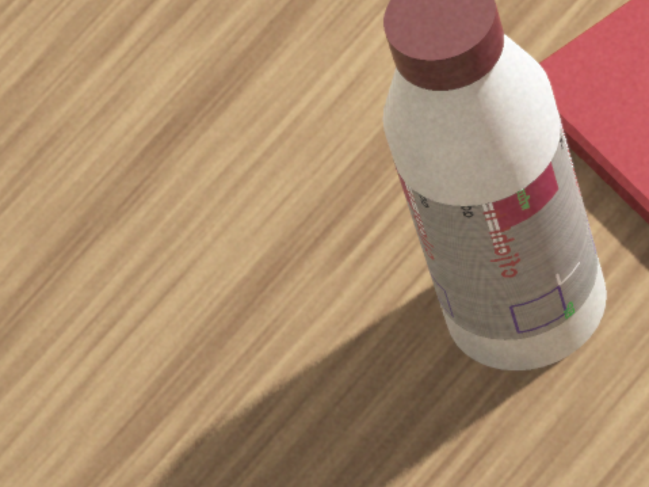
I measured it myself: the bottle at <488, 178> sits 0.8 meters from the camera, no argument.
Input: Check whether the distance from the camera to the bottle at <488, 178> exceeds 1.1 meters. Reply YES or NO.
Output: NO
